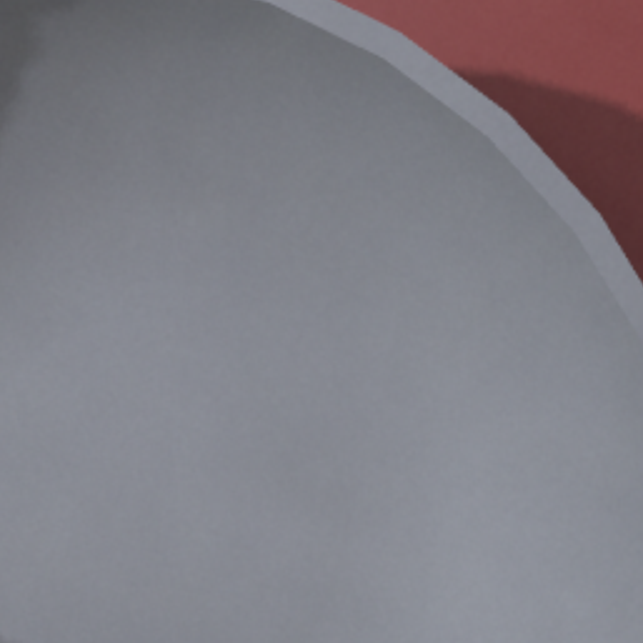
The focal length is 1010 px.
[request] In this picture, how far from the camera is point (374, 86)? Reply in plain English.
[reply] Point (374, 86) sits about 120 millimeters away.
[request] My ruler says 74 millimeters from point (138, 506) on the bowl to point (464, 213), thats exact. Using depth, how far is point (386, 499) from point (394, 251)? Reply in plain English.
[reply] Straight line: 40 millimeters.
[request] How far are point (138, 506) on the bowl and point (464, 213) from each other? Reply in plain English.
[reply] I get 74 millimeters.
